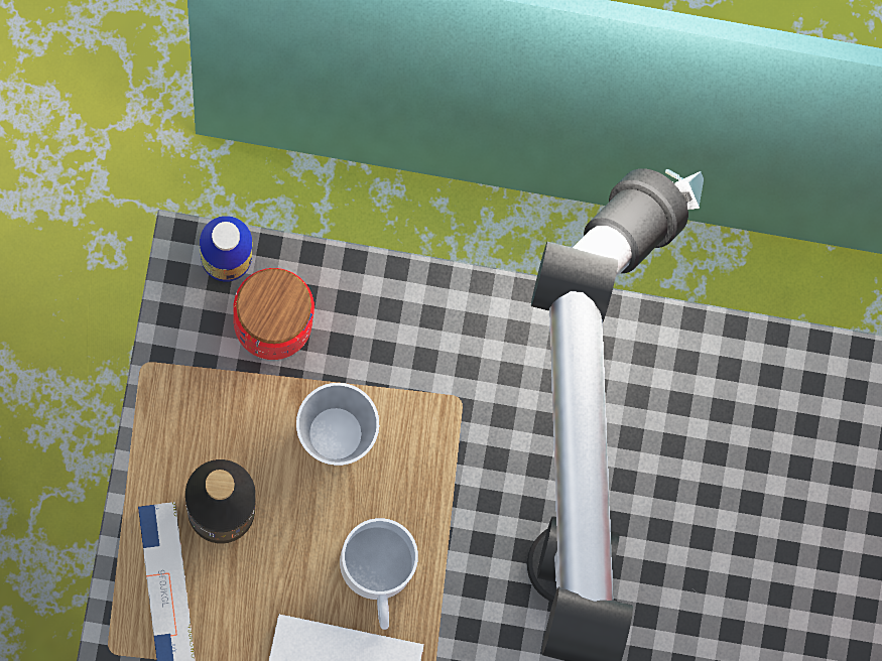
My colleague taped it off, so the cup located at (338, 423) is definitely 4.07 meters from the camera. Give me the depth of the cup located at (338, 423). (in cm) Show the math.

Depth = 407.0 cm (from the question)
Answer: 407.0 cm
